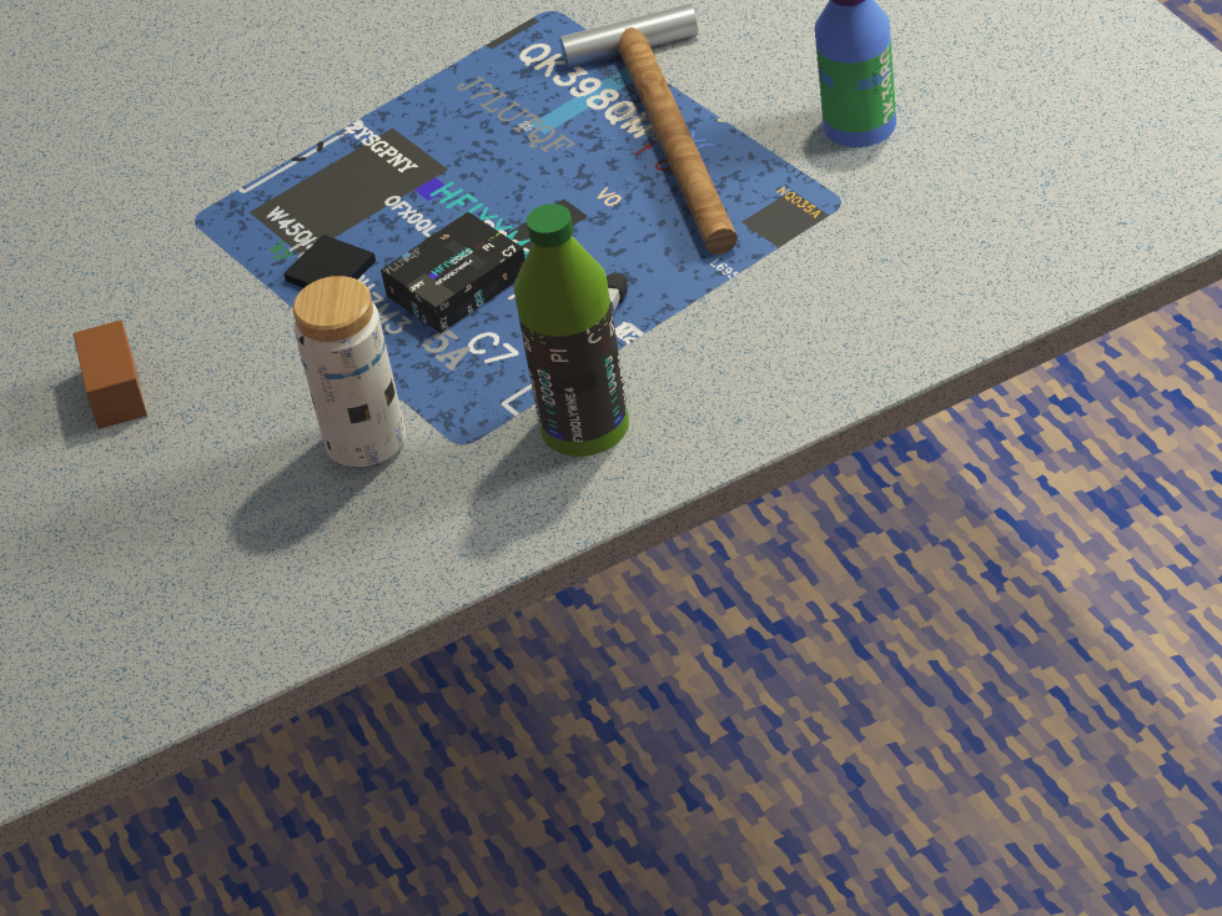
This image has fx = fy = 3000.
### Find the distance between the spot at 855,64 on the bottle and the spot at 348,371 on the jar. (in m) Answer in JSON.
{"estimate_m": 0.48}

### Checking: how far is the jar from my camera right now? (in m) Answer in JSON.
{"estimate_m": 2.09}

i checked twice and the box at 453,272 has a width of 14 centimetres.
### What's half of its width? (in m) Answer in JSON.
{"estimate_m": 0.07}

